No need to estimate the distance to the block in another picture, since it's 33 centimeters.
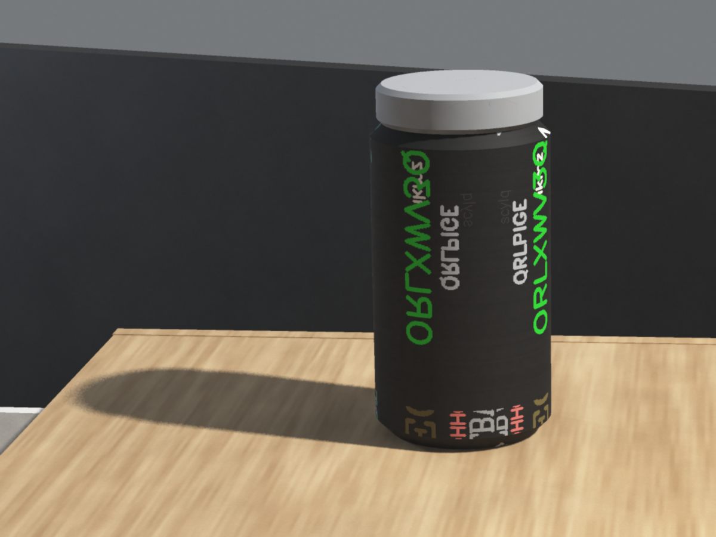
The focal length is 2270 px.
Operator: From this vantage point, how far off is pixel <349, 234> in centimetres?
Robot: roughly 144.1 centimeters
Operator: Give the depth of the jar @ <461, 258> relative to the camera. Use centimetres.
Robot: roughly 84.3 centimeters
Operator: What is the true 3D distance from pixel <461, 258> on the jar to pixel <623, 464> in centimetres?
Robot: roughly 9.8 centimeters
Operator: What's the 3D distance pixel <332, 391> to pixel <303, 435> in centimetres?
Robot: roughly 6.1 centimeters
